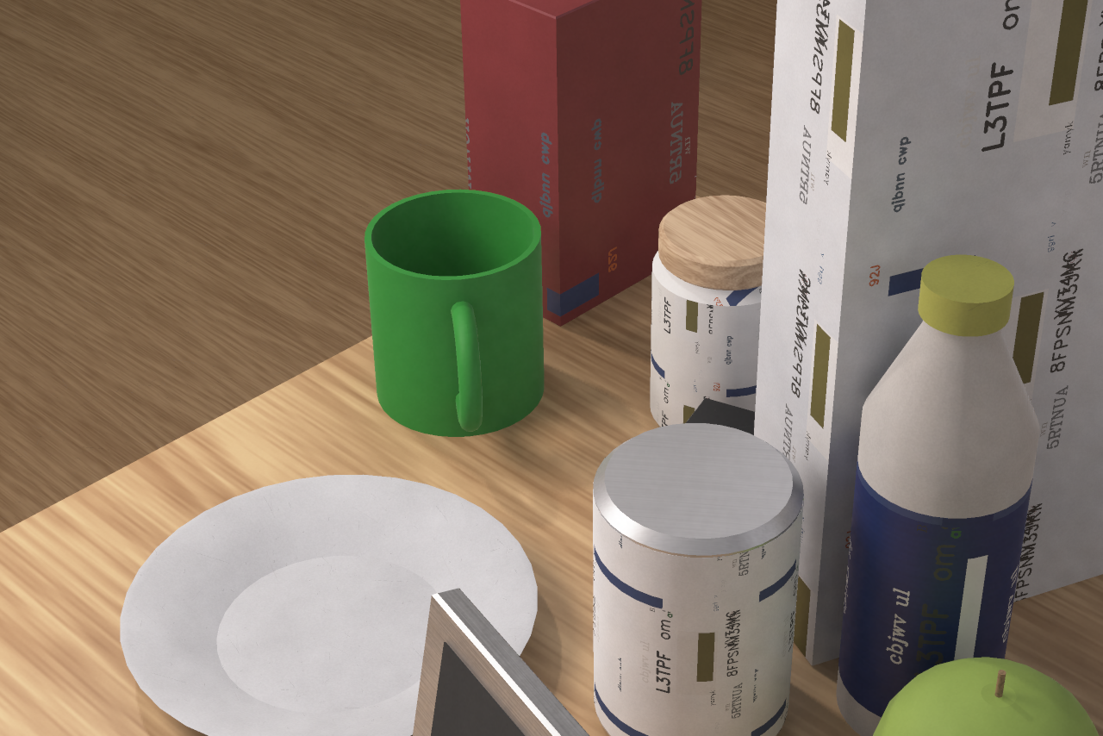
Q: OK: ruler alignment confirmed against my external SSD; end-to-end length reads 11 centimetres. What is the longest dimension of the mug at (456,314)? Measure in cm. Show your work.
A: Depth ≈ 90.5 cm
Endpoints: (451, 189), (459, 436)
Size in pixels = √((459 − 451)² + (436 − 189)²) = 247 px
Focal length ≈ 1970 px
Actual size = depth × size in pixels / focal length = 90.5 × 247 / 1970 = 11.3 cm
